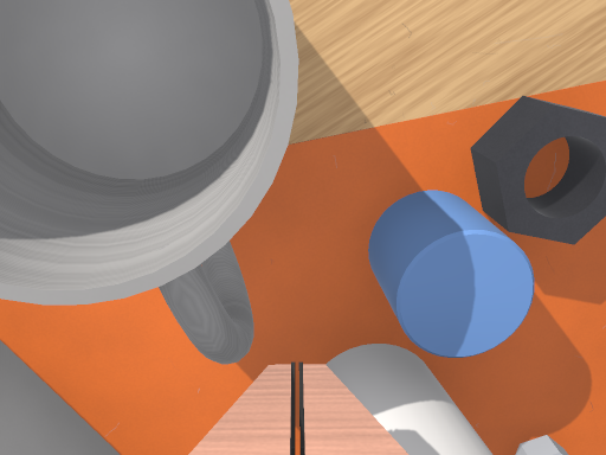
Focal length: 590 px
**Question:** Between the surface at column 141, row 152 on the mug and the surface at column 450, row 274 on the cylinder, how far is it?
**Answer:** Approx. 9.5 centimetres.

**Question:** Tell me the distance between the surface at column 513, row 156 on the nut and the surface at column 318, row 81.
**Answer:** Approx. 6.1 centimetres.

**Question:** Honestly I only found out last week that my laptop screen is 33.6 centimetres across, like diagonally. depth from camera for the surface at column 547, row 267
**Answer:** Approx. 20.7 centimetres.

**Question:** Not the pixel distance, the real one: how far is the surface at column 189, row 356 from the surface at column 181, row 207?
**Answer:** Approx. 8.2 centimetres.

